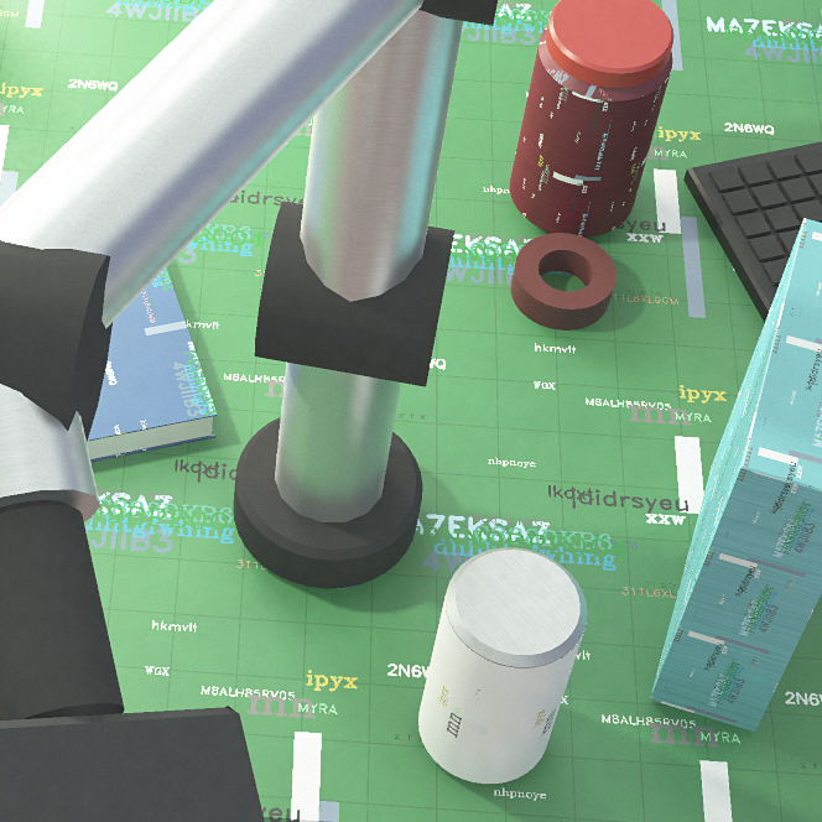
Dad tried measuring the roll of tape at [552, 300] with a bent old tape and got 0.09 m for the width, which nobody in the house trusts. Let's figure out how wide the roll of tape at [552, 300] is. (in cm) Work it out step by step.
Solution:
Distance: about 128.3 cm
Edges: (513, 267), (610, 295)
Apparent size = sqrt((610 - 513)^2 + (295 - 267)^2) = 101 px
Focal length: about 2220 px
Actual size = distance * apparent size / focal length = 128.3 * 101 / 2220 = 5.8 cm
